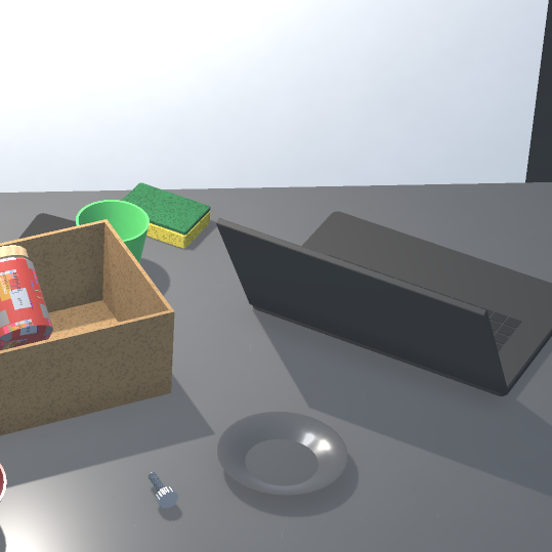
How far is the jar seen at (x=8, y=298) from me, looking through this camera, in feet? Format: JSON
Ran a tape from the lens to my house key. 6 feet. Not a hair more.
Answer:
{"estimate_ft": 10.9}
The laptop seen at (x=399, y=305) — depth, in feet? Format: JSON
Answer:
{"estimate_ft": 11}
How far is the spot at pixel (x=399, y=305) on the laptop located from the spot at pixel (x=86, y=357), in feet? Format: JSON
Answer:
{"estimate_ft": 1.2}
